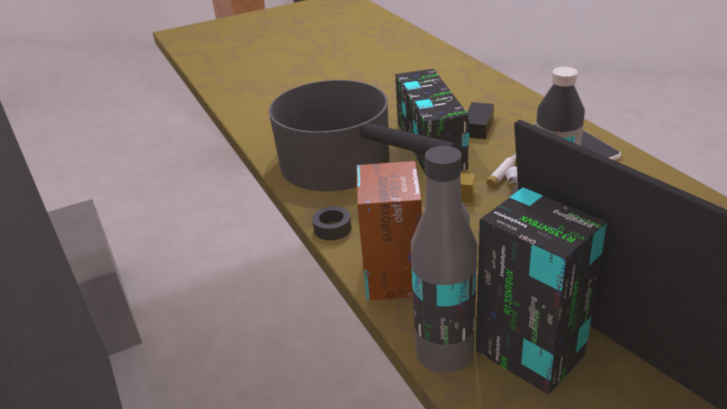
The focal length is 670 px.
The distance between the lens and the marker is 94 cm.
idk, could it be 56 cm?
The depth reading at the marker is 94 cm.
